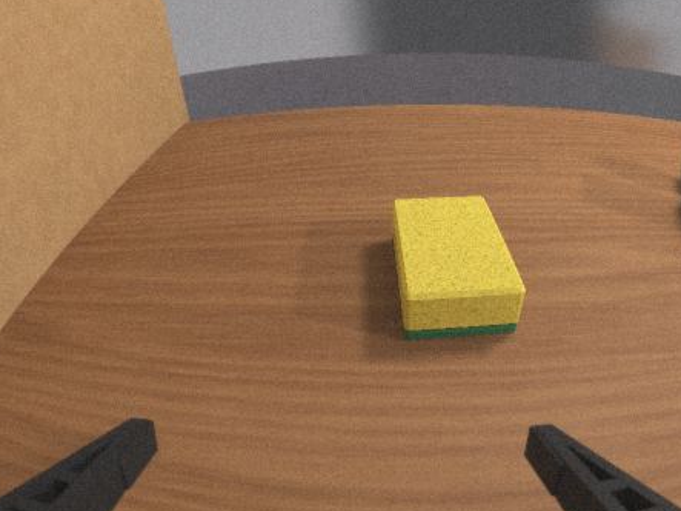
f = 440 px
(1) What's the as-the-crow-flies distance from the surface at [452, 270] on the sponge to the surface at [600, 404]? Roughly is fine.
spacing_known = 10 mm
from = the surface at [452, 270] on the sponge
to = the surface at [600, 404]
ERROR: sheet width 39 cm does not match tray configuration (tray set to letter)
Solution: About 10 cm, going by the photo. Is 10 mm a typo?
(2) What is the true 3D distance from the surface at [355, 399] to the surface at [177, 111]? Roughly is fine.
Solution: 46 cm
